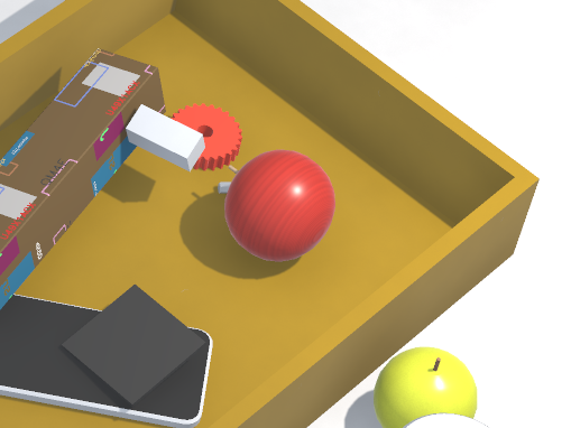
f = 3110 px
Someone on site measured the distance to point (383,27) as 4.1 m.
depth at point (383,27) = 4.1 m
